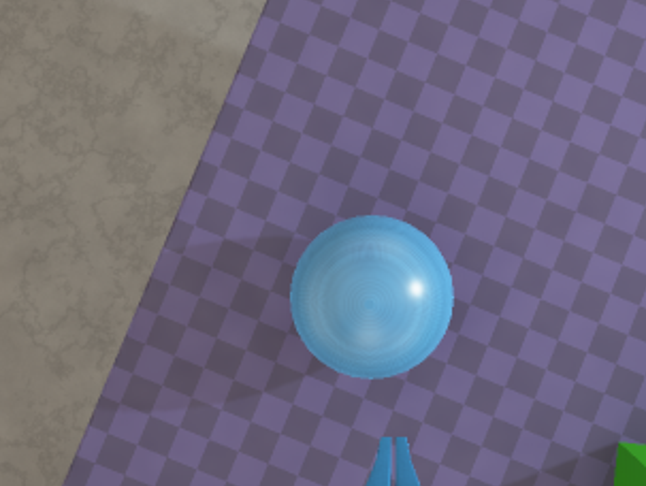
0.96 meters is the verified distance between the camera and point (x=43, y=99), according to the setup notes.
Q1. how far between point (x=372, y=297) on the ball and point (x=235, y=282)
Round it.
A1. 0.09 meters

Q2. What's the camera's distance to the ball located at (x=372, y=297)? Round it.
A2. 0.23 meters

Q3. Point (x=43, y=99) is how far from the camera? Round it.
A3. 0.96 meters

